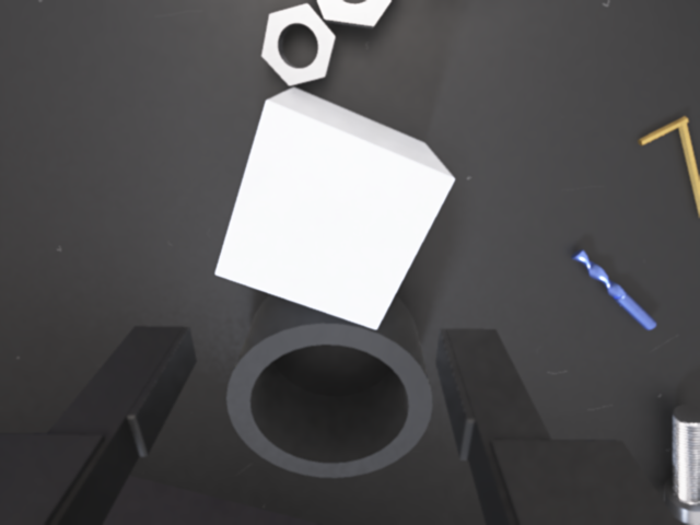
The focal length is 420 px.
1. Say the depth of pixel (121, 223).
211 millimetres
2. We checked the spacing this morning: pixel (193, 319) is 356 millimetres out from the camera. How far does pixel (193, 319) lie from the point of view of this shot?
356 millimetres
